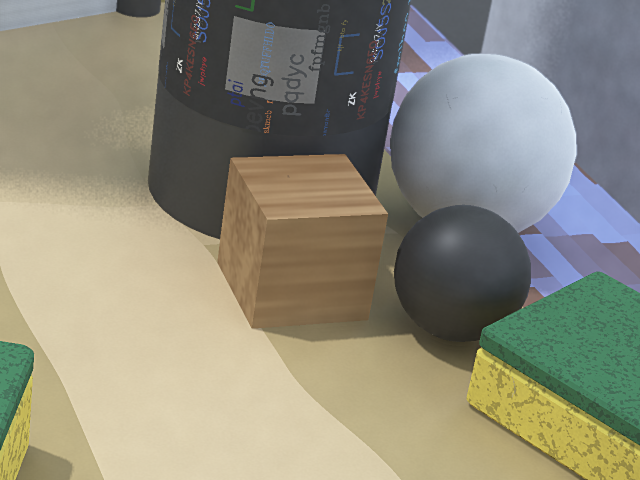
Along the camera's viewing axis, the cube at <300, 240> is 17.3 in out.
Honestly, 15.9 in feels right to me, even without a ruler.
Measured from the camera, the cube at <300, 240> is 17.3 in away.
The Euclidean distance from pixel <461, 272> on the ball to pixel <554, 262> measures 3.4 in.
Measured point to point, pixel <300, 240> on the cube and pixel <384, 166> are 4.7 in apart.
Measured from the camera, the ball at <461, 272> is 17.1 in away.
